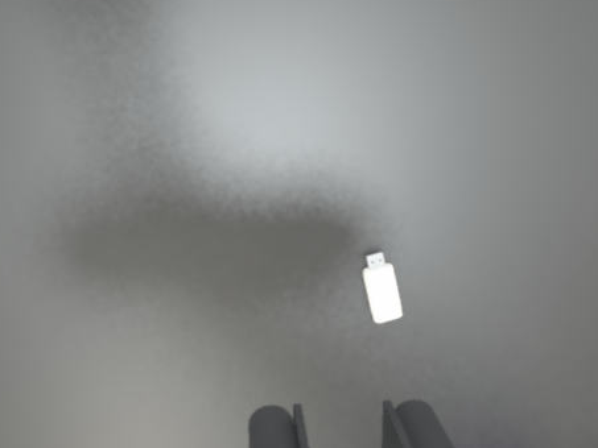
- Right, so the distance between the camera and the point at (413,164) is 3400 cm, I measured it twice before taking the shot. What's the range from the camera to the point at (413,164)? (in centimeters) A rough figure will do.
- 3400 cm can't be right. It looks like about 27 cm.
